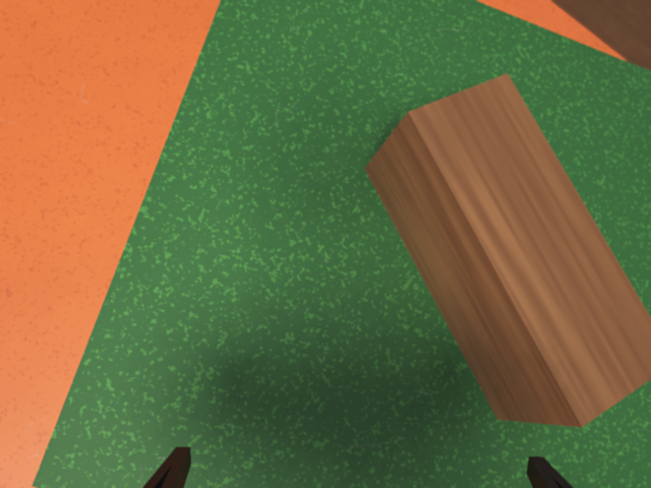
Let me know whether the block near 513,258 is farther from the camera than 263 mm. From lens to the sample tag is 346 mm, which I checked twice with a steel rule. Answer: no
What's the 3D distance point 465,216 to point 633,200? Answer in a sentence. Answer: The Euclidean distance from point 465,216 to point 633,200 measures 151 mm.
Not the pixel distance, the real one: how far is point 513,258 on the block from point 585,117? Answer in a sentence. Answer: Going straight from point 513,258 on the block to point 585,117 covers 149 mm.
